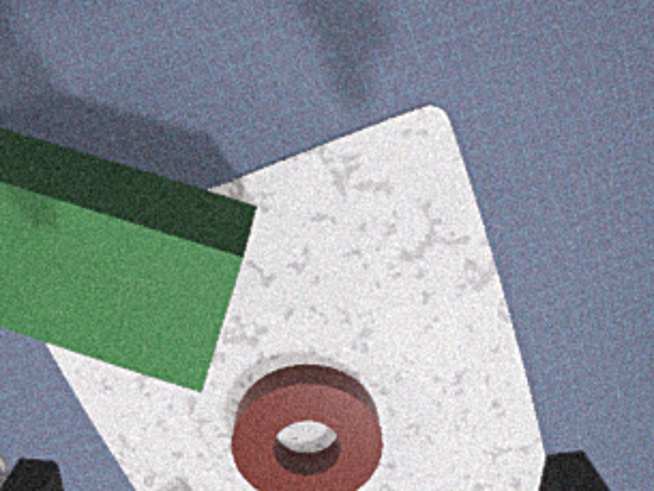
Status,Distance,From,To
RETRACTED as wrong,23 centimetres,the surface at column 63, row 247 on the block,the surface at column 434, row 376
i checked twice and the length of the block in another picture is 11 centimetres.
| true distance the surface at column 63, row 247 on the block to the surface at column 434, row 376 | 18.2 centimetres |
